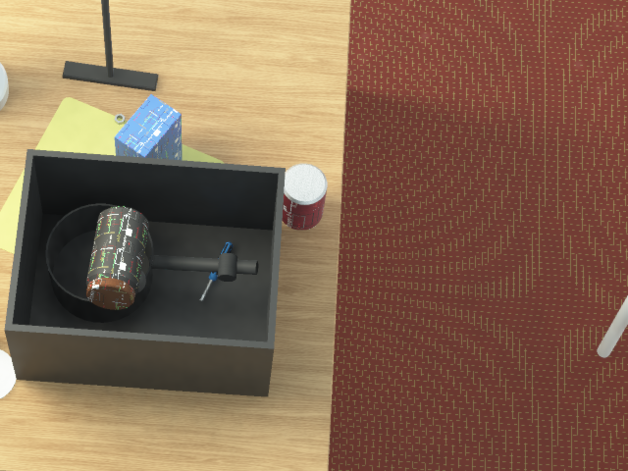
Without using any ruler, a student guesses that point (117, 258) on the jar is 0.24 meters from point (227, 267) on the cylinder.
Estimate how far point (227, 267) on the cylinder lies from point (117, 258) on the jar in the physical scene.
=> 0.19 meters
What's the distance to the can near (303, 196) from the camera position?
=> 3.05 meters
